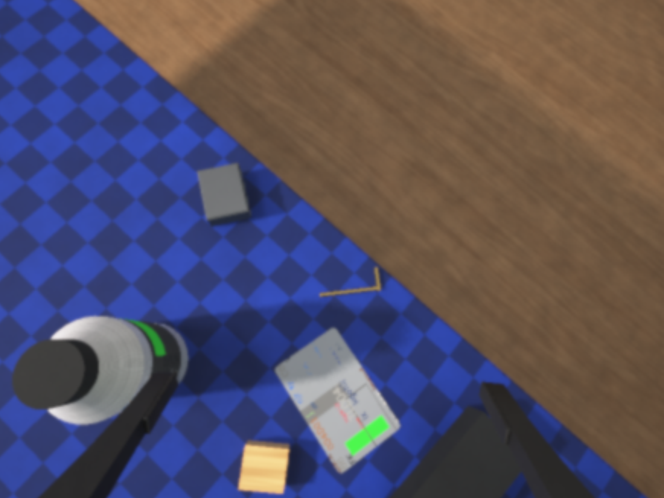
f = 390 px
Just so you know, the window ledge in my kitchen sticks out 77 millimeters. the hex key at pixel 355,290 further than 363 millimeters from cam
No
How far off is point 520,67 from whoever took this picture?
1356 millimeters
